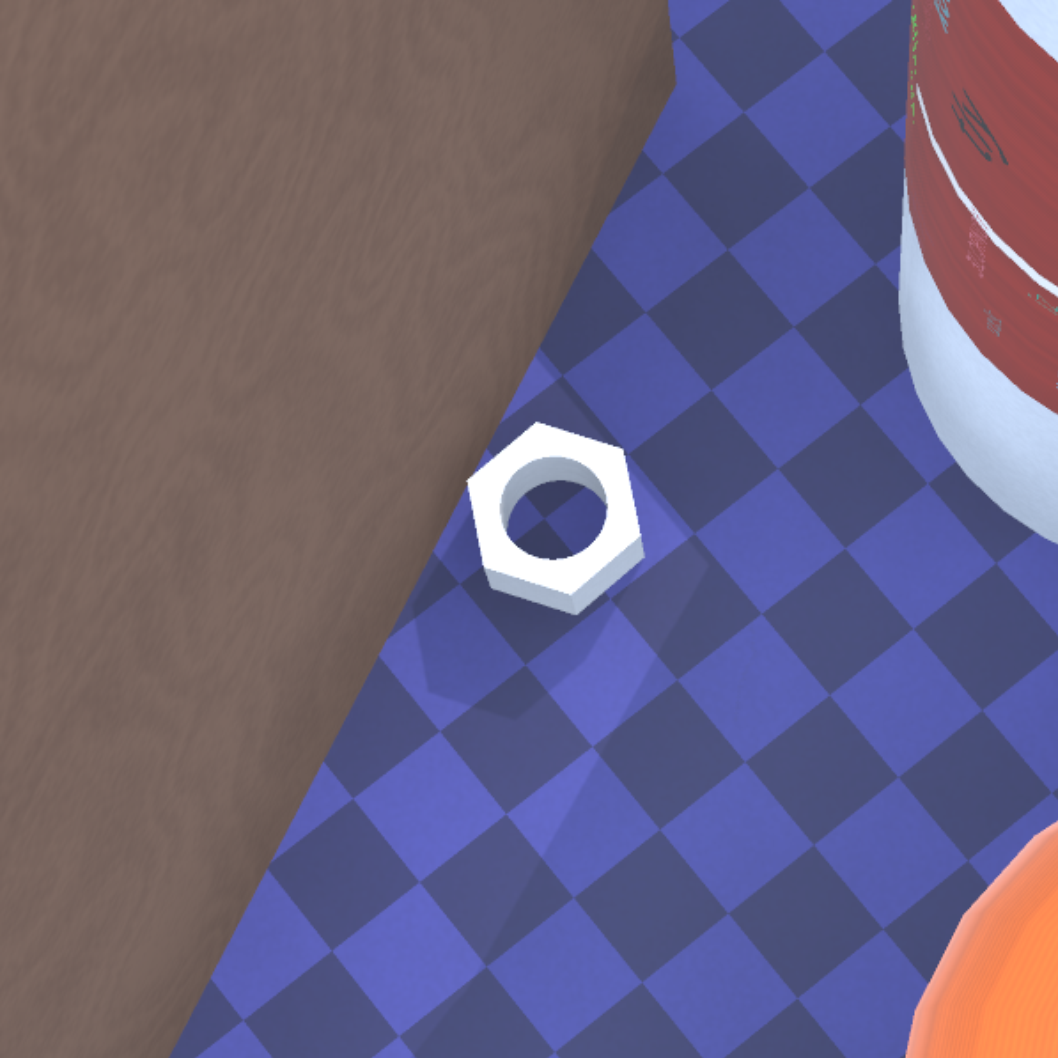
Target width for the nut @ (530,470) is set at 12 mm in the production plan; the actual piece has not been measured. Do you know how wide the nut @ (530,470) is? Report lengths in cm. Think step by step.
Depth ≈ 37.8 cm
Endpoints: (477, 534), (633, 502)
Size in pixels = sqrt((633 - 477)^2 + (534 - 502)^2) = 159 px
Focal length ≈ 3750 px
Real size = depth * size in pixels / focal length = 37.8 * 159 / 3750 = 1.6 cm
